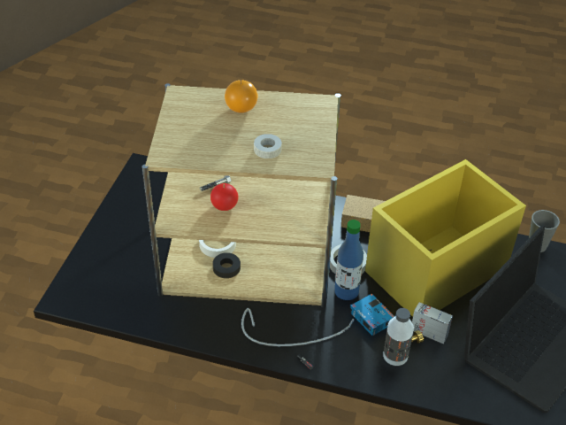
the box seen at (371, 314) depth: 6.8 ft
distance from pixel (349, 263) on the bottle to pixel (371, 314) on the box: 0.4 ft
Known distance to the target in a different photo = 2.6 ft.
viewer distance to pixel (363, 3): 14.5 ft
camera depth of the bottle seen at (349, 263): 6.7 ft
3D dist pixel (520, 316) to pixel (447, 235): 1 ft
